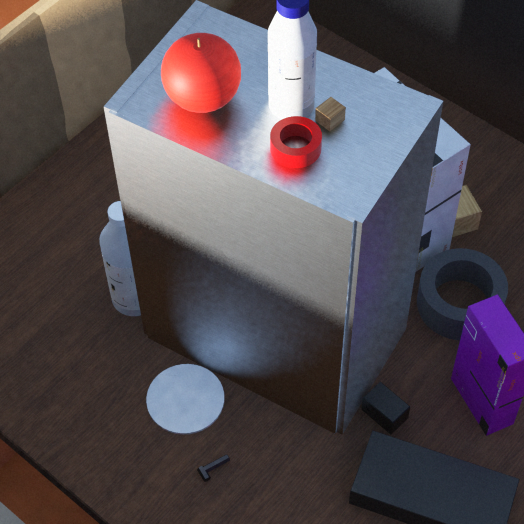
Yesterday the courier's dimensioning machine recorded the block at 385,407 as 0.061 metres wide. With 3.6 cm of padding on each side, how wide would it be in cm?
13.3 cm
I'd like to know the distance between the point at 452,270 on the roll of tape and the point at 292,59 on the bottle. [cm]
roughly 59.8 cm
